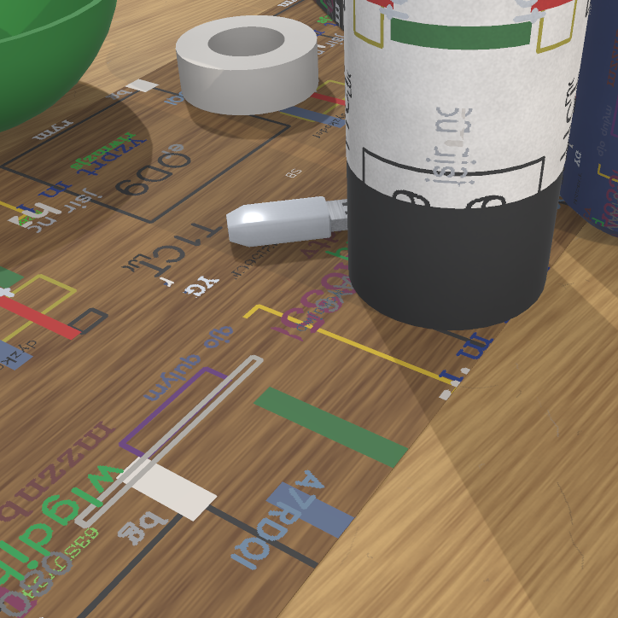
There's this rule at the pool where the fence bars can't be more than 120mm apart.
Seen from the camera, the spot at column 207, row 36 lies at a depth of 378mm.
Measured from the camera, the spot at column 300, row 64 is 359mm away.
